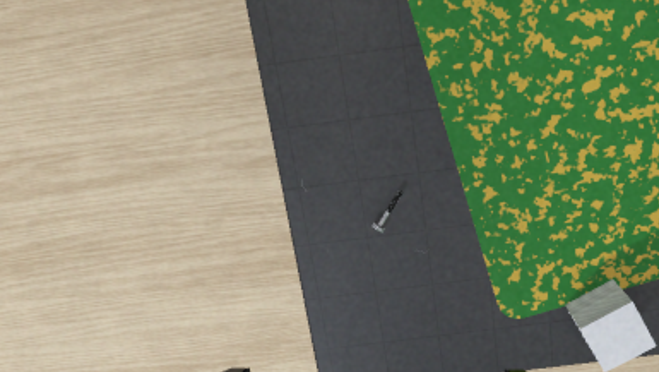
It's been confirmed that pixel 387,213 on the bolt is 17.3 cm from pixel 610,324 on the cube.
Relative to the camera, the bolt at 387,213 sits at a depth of 42.9 cm.
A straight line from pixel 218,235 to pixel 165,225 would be 10.2 cm long.
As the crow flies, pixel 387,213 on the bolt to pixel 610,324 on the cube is 17.3 cm.
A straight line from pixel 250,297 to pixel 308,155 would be 85 cm long.
